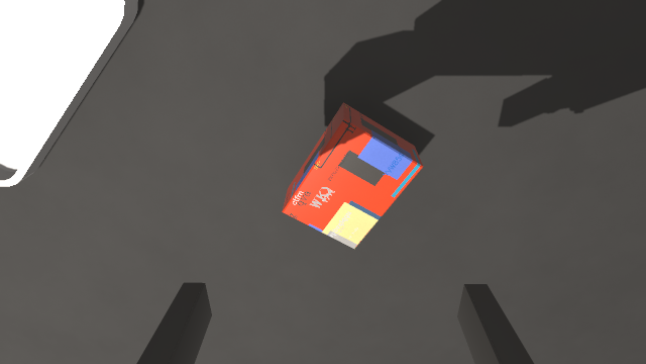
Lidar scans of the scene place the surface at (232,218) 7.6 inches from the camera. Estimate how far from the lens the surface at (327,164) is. 5.9 inches.
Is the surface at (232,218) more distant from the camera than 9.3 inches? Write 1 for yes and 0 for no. 0
